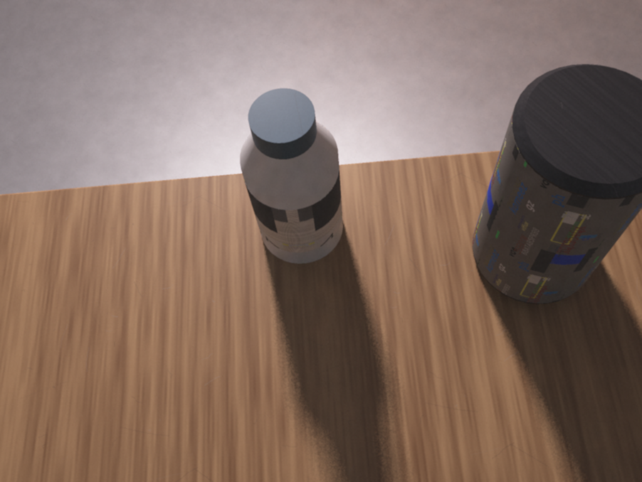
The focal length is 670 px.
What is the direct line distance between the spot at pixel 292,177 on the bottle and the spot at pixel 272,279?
0.088 m
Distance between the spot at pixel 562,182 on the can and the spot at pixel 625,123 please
0.037 m
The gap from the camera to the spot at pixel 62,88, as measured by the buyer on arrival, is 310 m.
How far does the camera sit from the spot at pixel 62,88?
About 1.635 m, going by the photo. Is 310 m a typo?
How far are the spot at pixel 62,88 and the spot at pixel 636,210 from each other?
1.601 m
